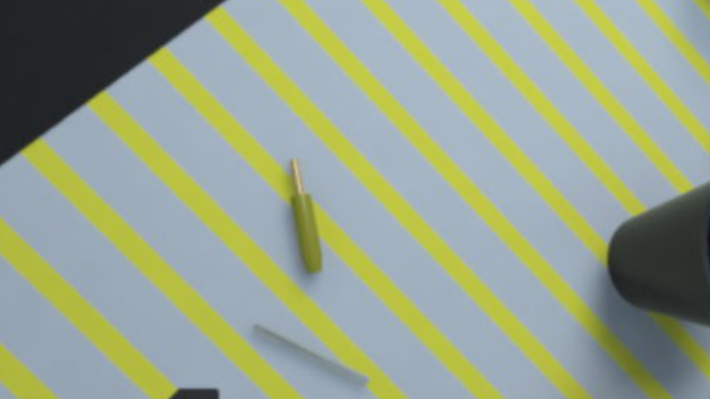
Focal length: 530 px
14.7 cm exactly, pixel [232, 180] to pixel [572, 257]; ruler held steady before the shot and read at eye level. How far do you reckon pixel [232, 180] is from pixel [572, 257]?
14.7 cm
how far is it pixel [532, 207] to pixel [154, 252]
roughly 15.4 cm
